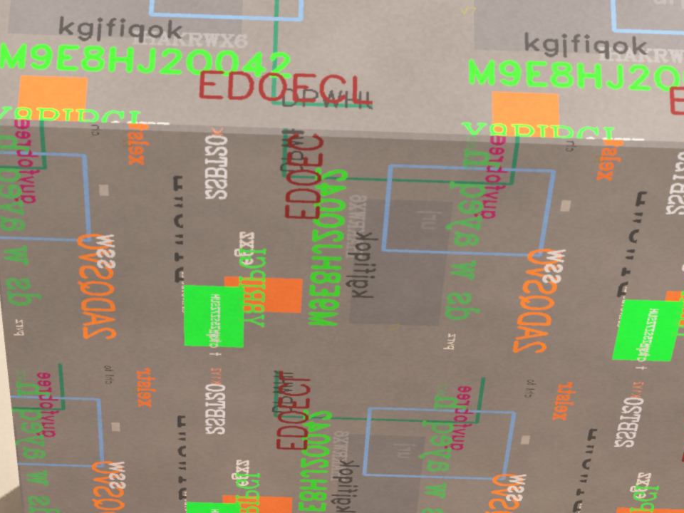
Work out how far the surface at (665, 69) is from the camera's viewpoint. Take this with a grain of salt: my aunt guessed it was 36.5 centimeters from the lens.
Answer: 50.2 centimeters
